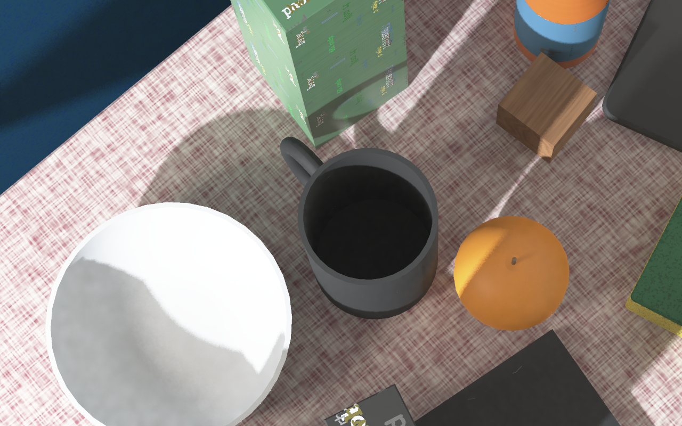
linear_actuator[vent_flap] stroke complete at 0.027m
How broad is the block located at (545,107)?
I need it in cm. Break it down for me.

Depth ≈ 100.7 cm
Opposite edges: (514, 84), (575, 130)
Apparent size = sqrt((575 - 514)^2 + (130 - 84)^2) = 76 px
Focal length ≈ 1710 px
Physical size = depth * apparent size / focal length = 100.7 * 76 / 1710 = 4.5 cm
